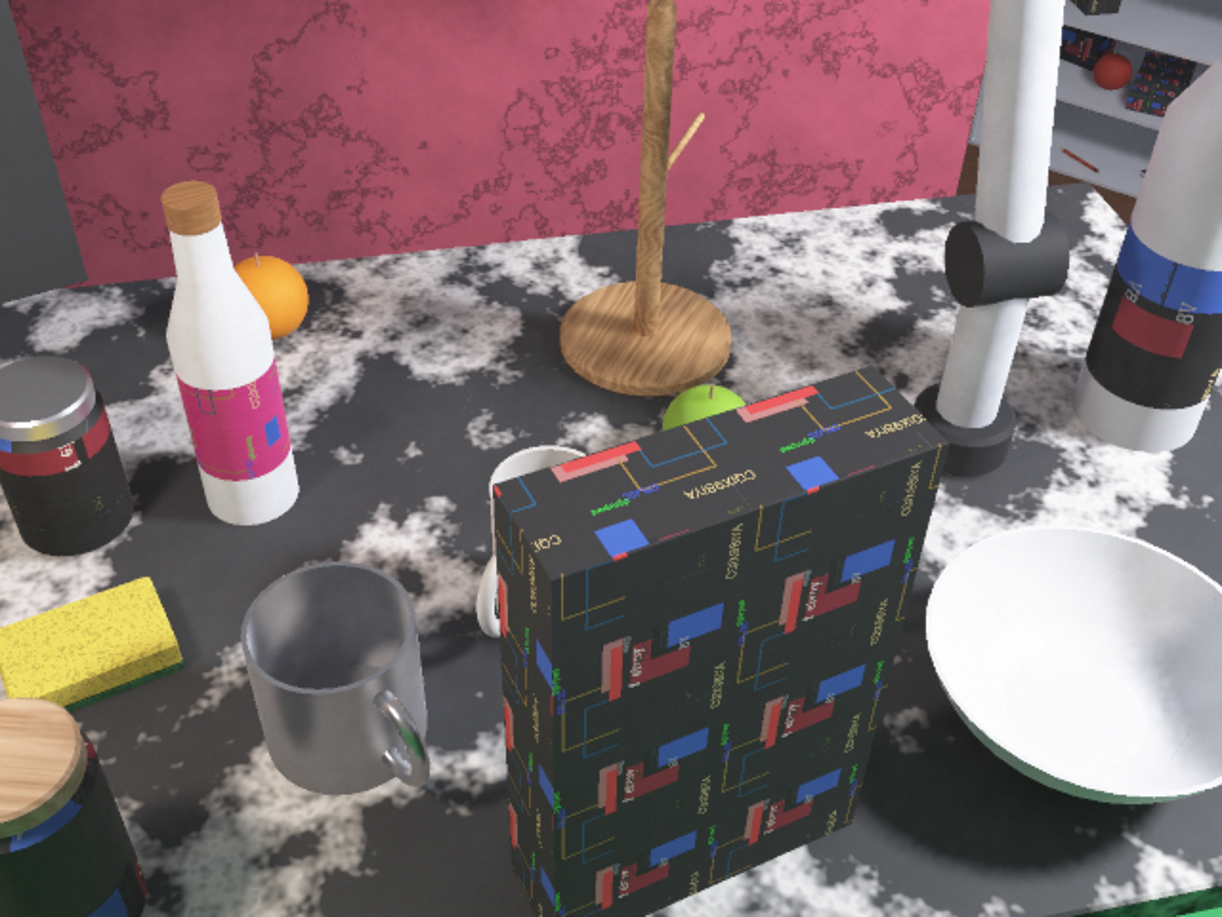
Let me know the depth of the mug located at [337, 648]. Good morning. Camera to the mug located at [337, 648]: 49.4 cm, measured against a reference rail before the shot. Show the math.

Distance from the camera = 49.4 cm (as stated)
There's nothing to calculate: the depth is 49.4 cm.
